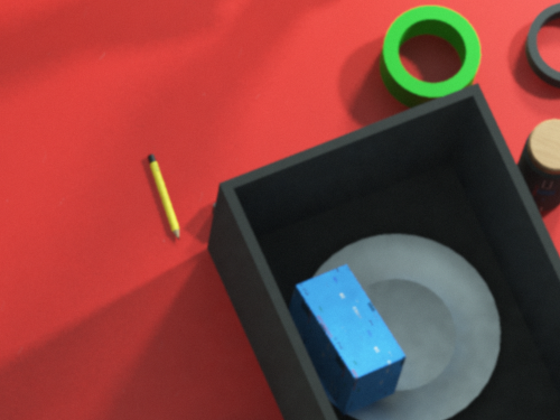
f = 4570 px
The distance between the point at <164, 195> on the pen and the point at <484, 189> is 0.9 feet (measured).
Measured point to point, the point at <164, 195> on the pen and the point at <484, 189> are 0.9 feet apart.
